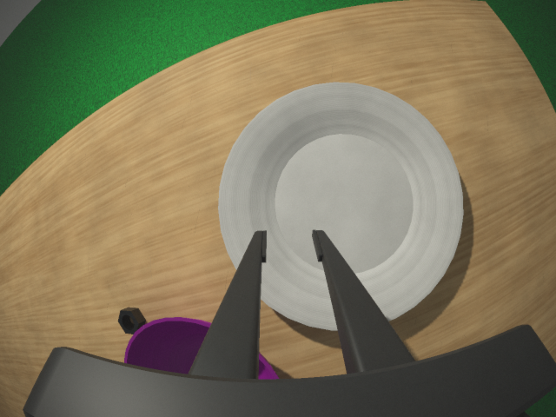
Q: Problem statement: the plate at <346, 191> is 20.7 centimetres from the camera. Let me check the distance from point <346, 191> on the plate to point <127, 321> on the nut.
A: Approx. 25.2 centimetres.
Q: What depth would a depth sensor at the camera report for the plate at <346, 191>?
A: 20.7 centimetres.
